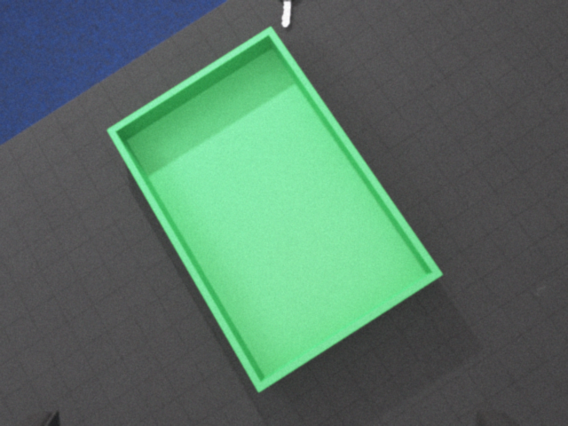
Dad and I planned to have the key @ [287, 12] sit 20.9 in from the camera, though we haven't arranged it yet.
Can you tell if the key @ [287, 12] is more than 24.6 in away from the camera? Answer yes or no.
No.
